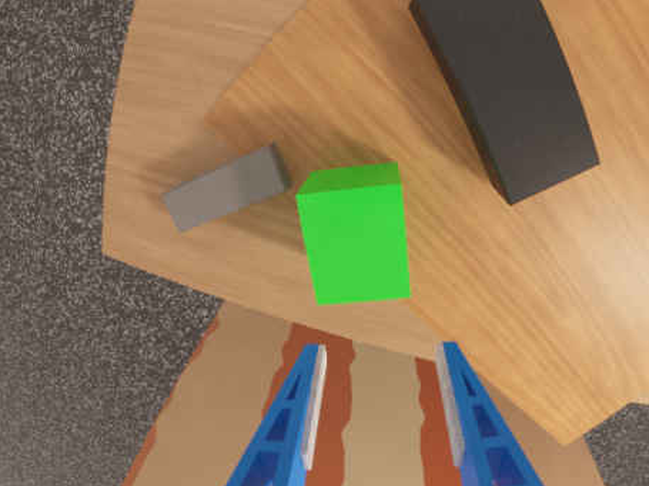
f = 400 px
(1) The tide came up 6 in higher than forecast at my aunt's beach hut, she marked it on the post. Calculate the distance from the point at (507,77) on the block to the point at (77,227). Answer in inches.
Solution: 55.6 in
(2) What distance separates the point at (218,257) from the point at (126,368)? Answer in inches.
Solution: 59.4 in
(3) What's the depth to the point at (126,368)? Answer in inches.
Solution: 57.2 in
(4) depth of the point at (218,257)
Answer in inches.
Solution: 9.5 in
